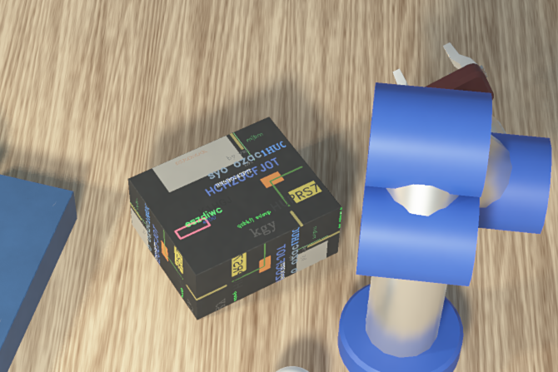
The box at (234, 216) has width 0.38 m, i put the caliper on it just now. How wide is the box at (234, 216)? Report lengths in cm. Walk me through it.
Actual size = 38.0 cm (from the question)
Answer: 38.0 cm
